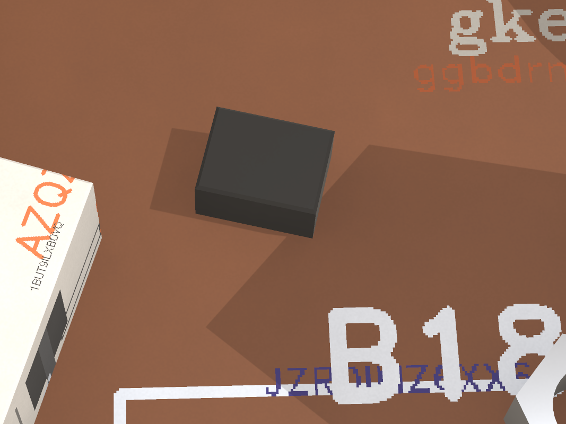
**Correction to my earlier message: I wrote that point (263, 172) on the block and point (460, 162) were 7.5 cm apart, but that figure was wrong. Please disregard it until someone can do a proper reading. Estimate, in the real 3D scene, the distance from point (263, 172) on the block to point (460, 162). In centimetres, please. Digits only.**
6.2

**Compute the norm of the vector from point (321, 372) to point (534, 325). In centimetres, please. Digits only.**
6.2

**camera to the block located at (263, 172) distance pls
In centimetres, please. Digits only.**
45.1

